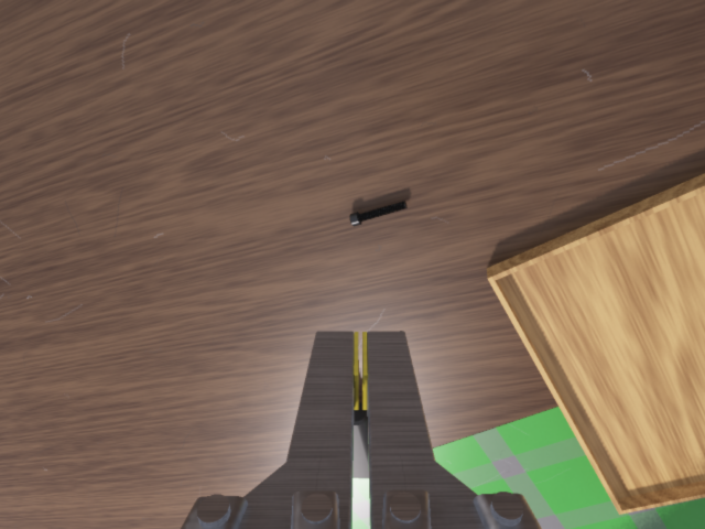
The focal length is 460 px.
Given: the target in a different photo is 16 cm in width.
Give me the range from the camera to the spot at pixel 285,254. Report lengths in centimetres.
23.4 cm.

